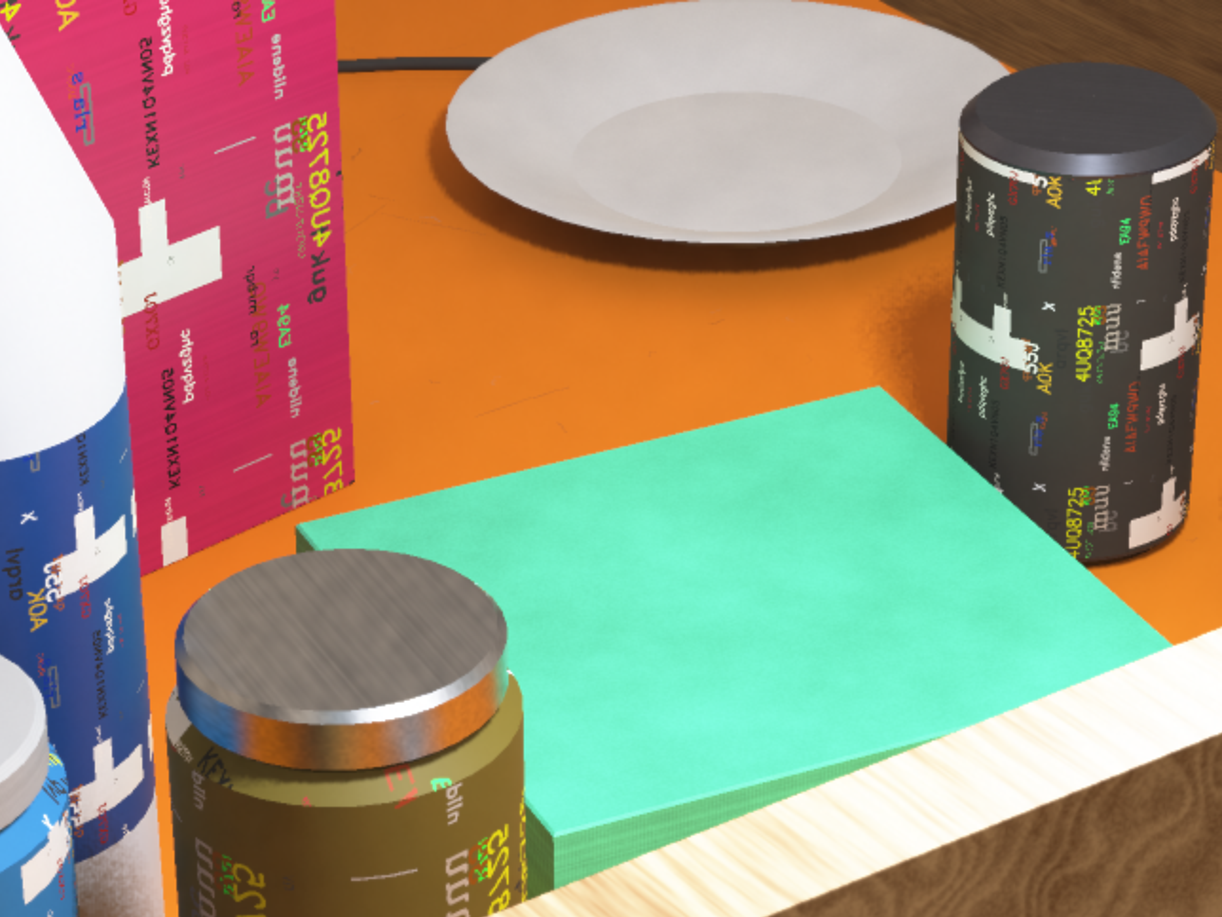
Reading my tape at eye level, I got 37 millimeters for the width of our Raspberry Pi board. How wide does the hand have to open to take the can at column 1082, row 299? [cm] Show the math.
Distance ≈ 117.1 cm
Edge pixels: (953, 309), (1201, 319)
Apparent size = √((1201 - 953)² + (319 - 309)²) = 248 px
Focal length ≈ 4430 px
Real size = distance × apparent size / focal length = 117.1 × 248 / 4430 = 6.6 cm
